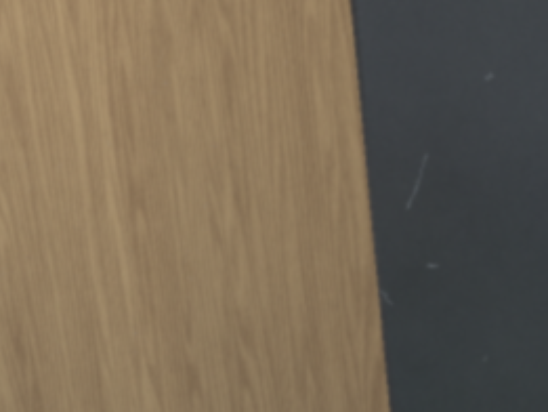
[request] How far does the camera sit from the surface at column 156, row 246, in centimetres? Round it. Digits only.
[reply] 94
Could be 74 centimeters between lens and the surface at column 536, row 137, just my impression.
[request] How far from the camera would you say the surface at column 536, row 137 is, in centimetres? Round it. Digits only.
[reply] 24
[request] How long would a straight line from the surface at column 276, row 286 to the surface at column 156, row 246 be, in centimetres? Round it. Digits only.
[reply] 15
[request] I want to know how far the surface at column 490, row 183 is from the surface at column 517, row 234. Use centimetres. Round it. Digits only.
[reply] 2
